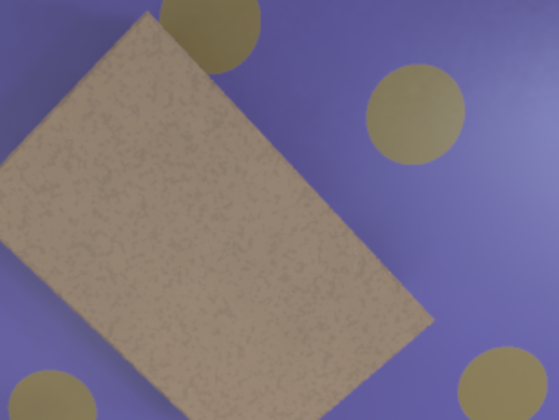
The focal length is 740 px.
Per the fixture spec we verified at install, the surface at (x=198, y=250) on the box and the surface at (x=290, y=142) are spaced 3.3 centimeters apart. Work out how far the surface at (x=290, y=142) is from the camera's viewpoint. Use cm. about 14.1 cm
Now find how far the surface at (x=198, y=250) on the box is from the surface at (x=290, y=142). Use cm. 3.3 cm
